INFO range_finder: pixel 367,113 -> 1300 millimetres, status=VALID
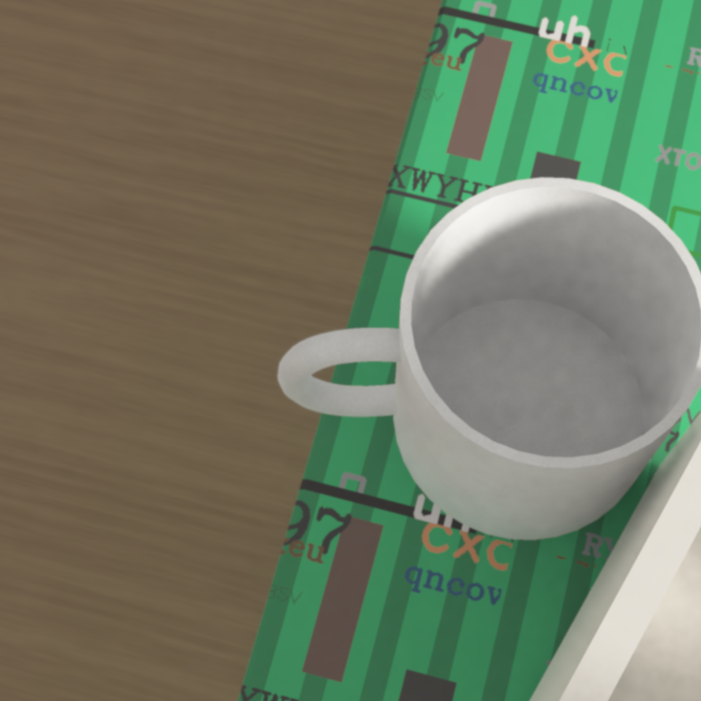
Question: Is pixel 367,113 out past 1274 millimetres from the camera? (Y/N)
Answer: Y

